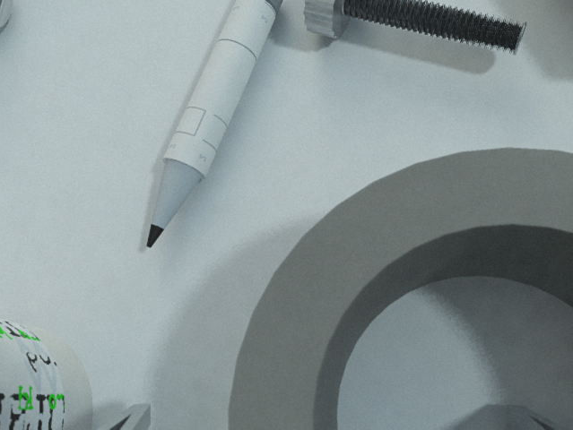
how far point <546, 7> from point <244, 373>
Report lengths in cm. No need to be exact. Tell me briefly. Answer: About 15 cm apart.
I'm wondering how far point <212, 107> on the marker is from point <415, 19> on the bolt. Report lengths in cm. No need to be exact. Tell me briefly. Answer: Around 7 cm.
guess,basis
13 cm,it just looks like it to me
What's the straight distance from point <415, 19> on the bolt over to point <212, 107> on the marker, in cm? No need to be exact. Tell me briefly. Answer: roughly 7 cm
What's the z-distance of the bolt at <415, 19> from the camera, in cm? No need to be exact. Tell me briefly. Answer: It's about 17 cm away.
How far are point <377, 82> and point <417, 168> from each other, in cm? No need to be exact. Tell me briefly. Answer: Roughly 7 cm in a straight line.
